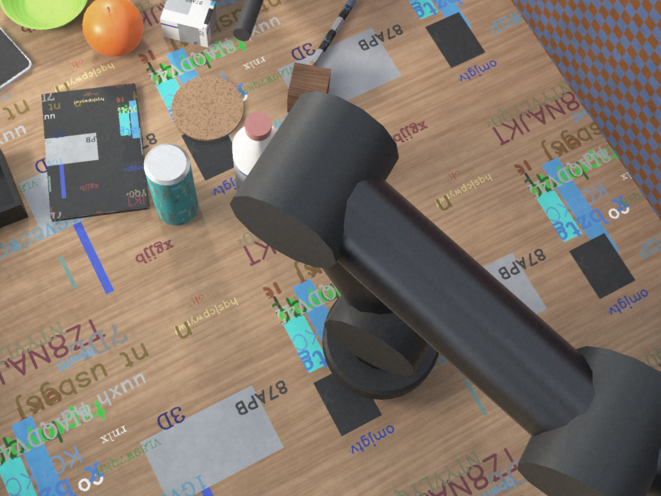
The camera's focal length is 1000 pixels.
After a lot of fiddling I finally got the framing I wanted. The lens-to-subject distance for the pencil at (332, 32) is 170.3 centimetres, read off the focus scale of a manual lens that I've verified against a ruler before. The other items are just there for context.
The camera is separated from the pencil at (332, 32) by 170.3 centimetres.
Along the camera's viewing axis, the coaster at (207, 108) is 165 centimetres out.
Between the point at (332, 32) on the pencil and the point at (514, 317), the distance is 79.9 centimetres.
